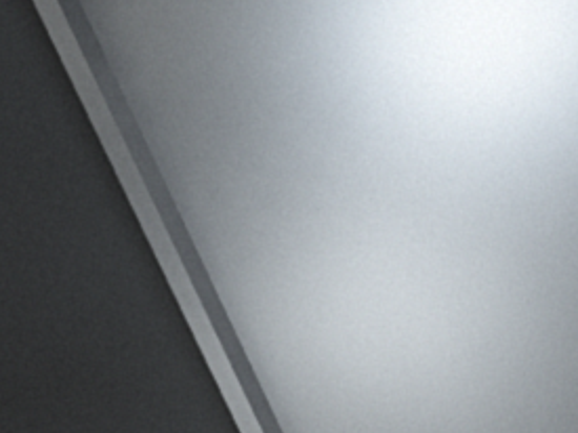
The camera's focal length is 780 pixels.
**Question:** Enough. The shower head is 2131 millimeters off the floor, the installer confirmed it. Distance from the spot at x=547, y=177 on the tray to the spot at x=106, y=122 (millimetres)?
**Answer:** 163 millimeters.

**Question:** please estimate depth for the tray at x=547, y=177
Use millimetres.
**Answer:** 296 millimeters.

